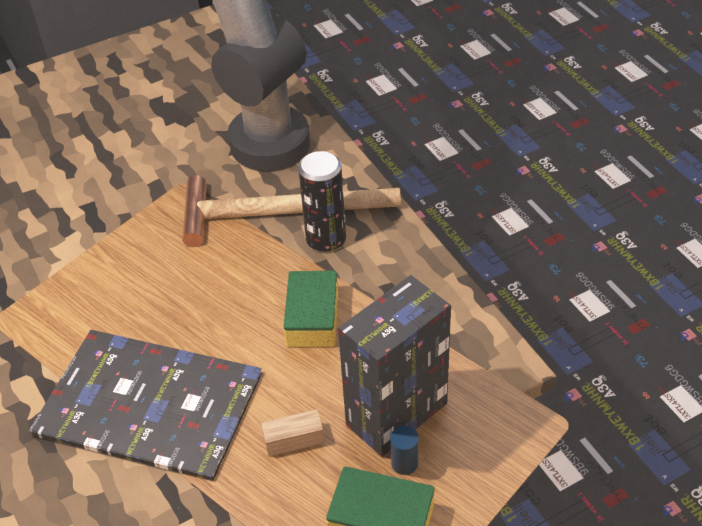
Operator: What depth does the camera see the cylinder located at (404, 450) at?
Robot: 1120 millimetres
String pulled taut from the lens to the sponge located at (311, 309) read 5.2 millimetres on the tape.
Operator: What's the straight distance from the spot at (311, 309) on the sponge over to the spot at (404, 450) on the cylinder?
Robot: 231 millimetres
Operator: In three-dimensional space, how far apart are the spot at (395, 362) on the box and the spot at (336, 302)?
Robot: 254 millimetres
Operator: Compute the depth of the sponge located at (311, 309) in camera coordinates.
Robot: About 1271 millimetres, going by the photo. Is 5.2 millimetres a typo?
